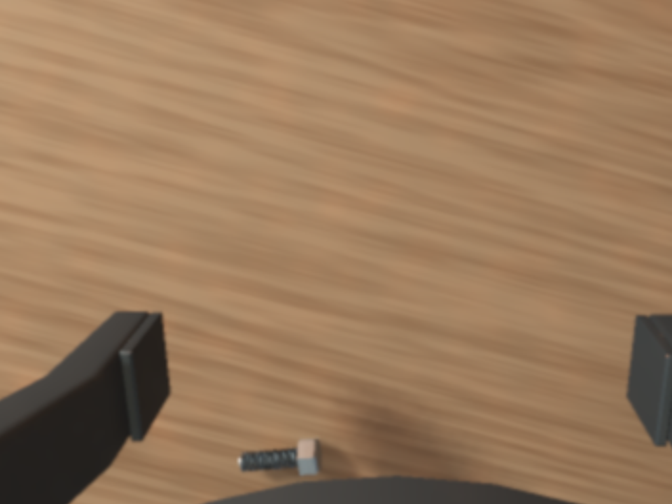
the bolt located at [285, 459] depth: 20.2 cm.
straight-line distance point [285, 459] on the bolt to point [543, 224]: 9.9 cm.
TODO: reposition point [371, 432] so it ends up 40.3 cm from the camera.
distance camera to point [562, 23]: 16.3 cm.
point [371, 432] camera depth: 20.4 cm.
